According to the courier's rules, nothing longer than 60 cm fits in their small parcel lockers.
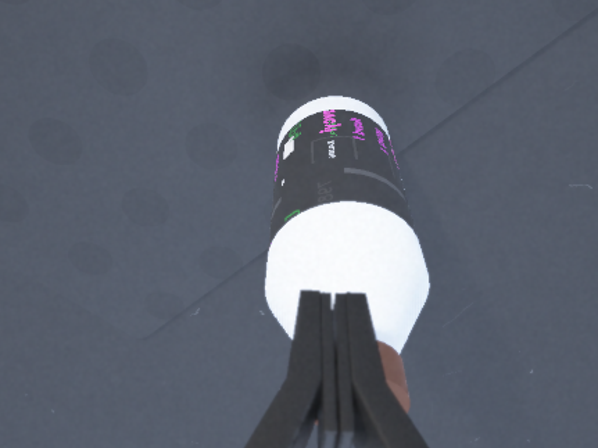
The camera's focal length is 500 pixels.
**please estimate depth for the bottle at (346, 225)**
Approx. 16.2 cm

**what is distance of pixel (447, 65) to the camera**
Approx. 23.4 cm

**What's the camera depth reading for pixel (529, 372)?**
Approx. 37.8 cm

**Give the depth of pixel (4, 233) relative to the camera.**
Approx. 29.8 cm

